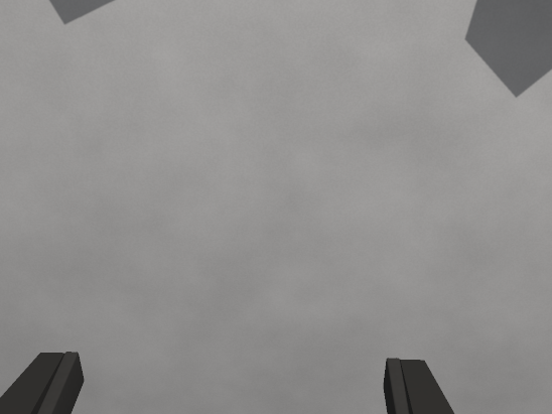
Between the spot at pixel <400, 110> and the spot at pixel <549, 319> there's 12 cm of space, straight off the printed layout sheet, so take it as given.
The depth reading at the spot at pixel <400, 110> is 22.2 cm.
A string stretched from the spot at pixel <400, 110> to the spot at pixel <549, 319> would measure 12 cm.
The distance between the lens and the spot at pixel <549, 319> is 26.8 cm.
